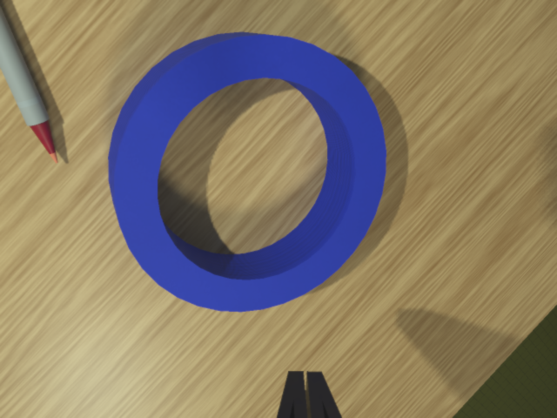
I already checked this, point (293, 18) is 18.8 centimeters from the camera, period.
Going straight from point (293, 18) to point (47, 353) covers 15.5 centimeters.
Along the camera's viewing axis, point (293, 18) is 18.8 centimeters out.
